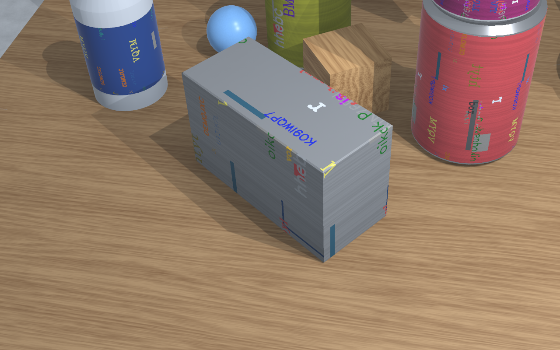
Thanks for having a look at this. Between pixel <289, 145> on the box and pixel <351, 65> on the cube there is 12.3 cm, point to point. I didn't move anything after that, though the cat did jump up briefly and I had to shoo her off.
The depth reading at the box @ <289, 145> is 43.2 cm.
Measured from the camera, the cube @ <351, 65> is 53.2 cm away.
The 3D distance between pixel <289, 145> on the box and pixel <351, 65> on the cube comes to 12.3 cm.
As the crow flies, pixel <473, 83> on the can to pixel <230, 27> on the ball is 20.6 cm.
